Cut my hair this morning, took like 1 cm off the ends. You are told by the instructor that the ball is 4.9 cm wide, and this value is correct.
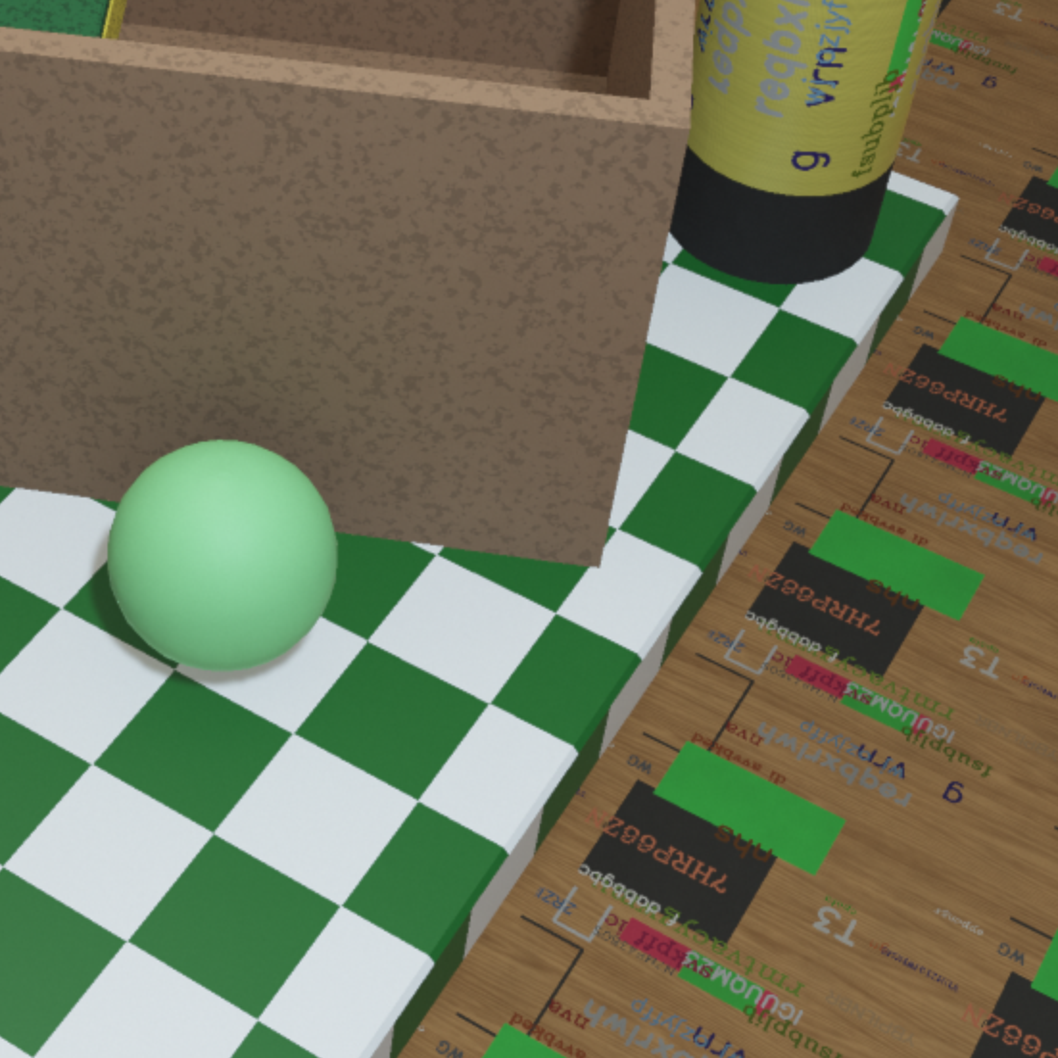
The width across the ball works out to 4.9 cm.
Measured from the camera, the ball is 47 cm away.
